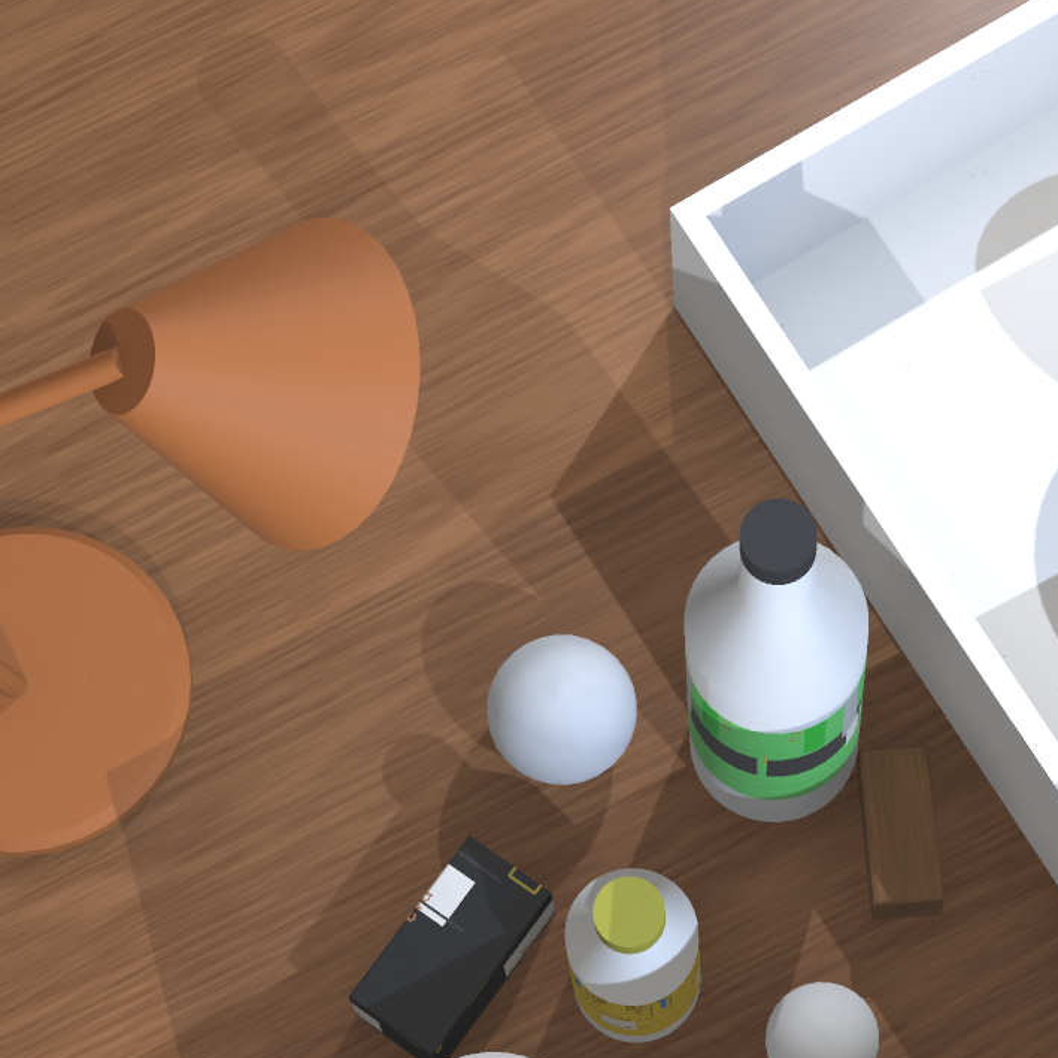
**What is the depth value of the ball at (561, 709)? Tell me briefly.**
The ball at (561, 709) sits about 1.88 m away.

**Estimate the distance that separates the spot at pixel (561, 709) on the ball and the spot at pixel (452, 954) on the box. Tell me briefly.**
Around 0.12 m, point to point.

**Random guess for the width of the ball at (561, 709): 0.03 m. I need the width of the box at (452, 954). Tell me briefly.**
roughly 0.05 m

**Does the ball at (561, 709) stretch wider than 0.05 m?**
Yes.

